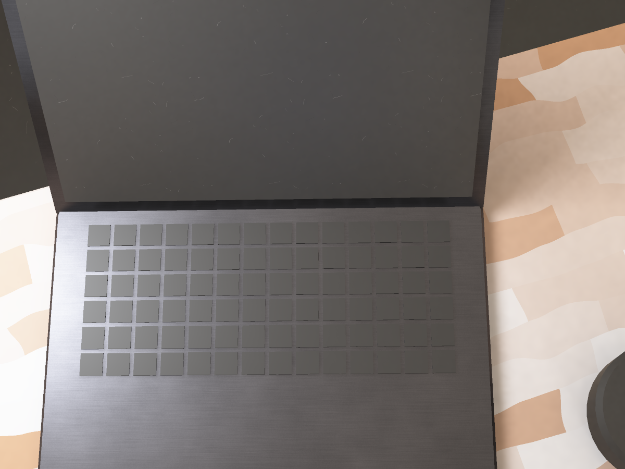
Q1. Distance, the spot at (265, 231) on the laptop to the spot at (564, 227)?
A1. 0.219 m.

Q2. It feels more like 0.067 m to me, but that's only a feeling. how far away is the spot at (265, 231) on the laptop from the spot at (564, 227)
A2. 0.219 m.

